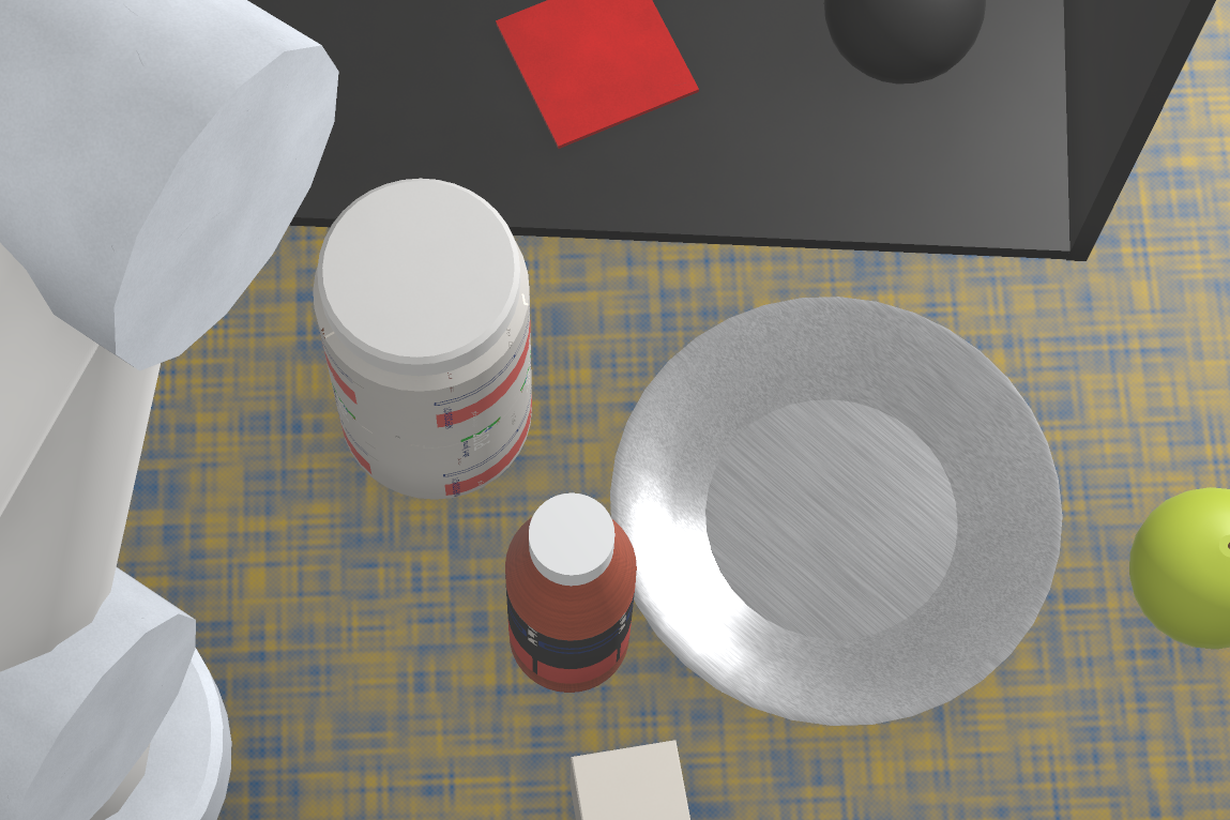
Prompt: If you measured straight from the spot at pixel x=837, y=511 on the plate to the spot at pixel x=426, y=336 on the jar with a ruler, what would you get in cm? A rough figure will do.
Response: roughly 22 cm

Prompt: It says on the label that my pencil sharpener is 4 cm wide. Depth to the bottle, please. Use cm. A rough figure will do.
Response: The camera is 88 cm from the bottle.

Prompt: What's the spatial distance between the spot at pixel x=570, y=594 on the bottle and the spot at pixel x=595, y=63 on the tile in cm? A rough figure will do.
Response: I get 28 cm.

